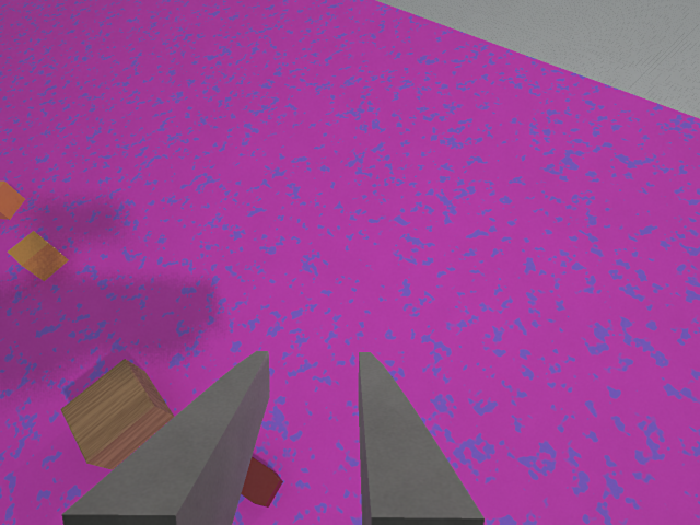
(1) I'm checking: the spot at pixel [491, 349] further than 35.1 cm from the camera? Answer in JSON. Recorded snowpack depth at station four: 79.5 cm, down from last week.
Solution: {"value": false}
